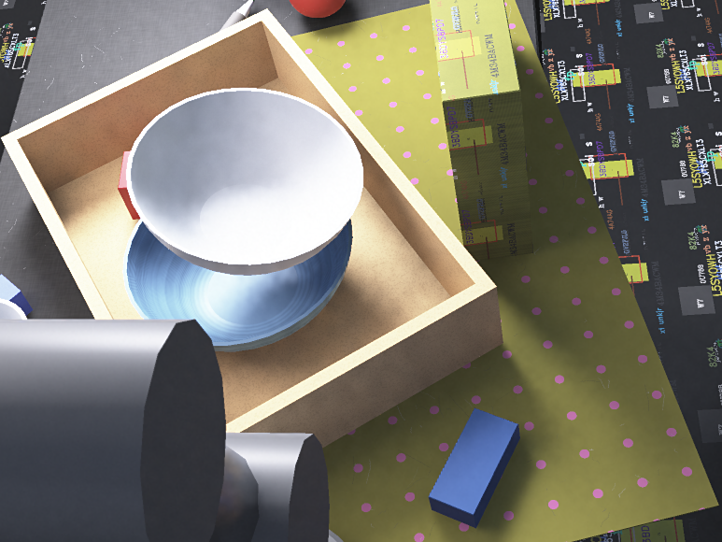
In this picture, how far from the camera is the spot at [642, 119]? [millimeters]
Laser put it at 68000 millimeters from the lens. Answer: I think there's been a mix-up: it looks like 2294 millimeters, not 68000 millimeters.
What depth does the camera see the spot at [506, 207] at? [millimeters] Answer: around 934 millimeters
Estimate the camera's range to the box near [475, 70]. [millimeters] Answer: around 852 millimeters
